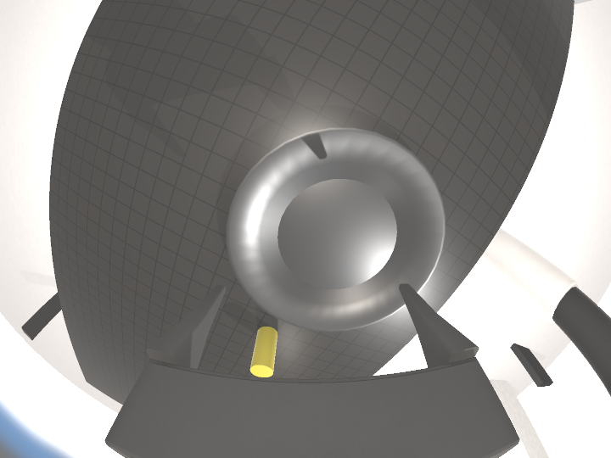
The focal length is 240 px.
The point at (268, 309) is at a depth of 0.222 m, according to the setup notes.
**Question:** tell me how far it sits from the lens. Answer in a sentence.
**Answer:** You said it's 0.222 m.

